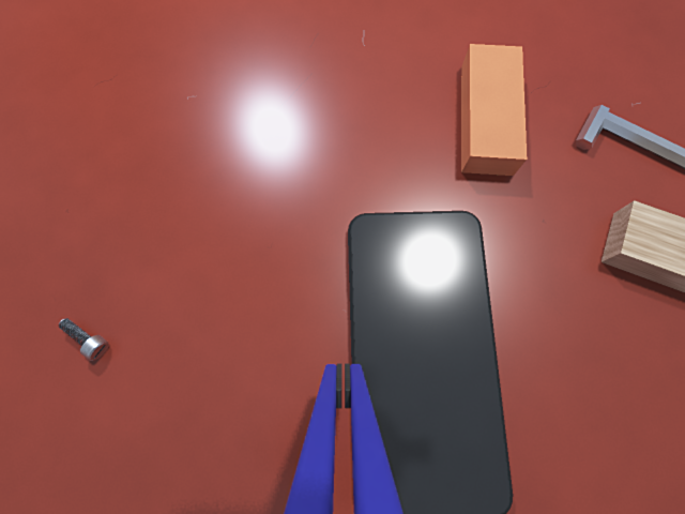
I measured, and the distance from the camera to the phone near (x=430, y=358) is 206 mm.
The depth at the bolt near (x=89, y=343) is 207 mm.
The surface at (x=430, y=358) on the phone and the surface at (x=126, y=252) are 166 mm apart.
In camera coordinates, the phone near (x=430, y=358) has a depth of 206 mm.
